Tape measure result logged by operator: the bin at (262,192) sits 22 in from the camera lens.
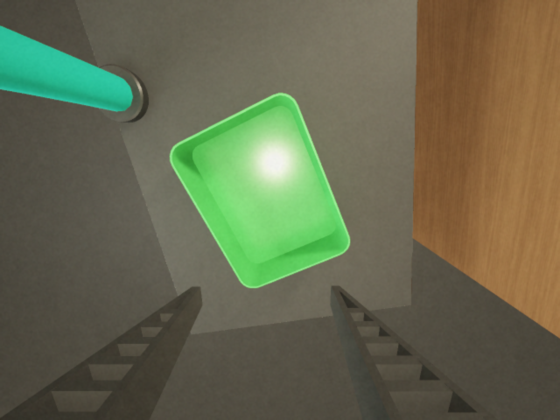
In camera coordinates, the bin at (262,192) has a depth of 22 in.
